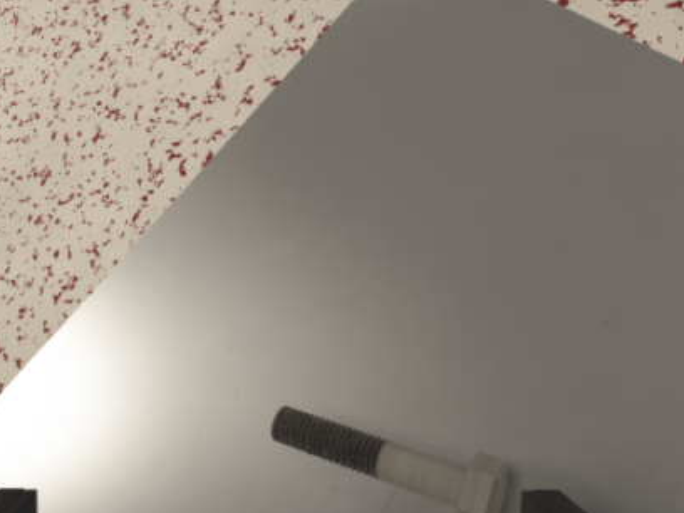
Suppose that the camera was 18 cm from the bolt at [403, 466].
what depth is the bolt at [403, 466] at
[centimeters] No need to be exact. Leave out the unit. 18
